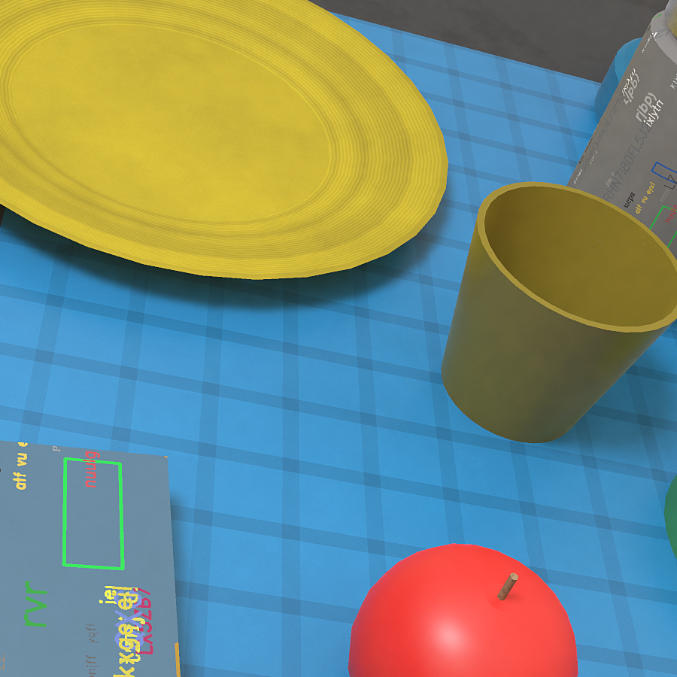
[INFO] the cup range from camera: 50.1 cm
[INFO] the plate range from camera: 62.6 cm
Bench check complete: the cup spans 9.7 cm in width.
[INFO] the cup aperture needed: 9.7 cm
